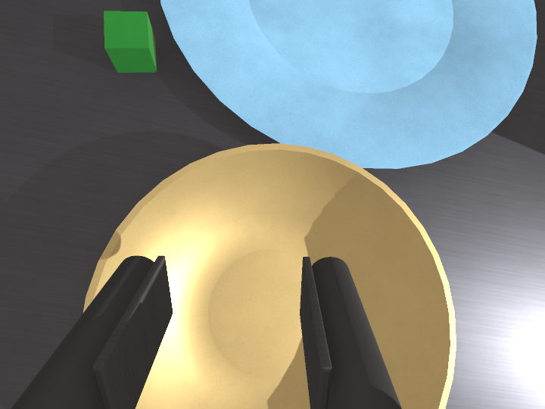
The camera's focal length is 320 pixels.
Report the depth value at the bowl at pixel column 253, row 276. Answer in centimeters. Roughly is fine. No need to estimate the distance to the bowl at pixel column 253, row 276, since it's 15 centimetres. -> 15
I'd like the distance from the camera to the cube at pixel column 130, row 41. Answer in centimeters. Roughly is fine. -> 15
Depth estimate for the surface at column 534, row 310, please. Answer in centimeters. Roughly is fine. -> 17
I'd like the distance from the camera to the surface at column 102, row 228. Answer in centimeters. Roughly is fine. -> 15
